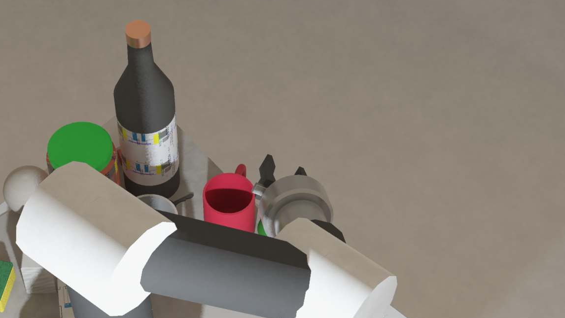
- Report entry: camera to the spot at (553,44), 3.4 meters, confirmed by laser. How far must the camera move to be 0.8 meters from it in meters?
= 2.6
